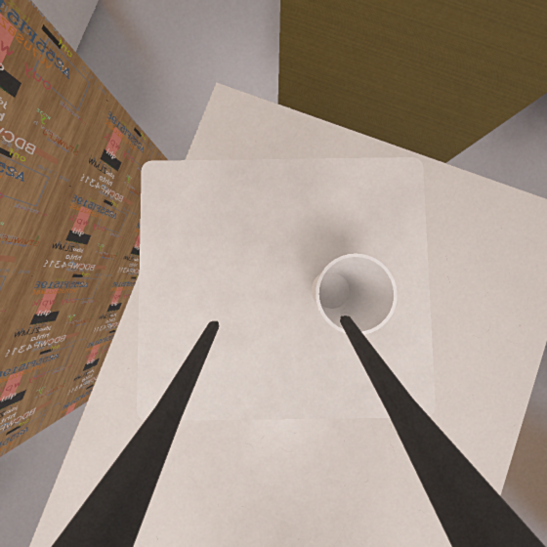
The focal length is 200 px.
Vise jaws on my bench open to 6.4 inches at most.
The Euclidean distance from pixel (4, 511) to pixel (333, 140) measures 81 inches.
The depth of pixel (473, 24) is 13 inches.
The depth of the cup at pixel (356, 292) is 9 inches.
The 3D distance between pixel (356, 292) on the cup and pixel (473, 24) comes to 20 inches.
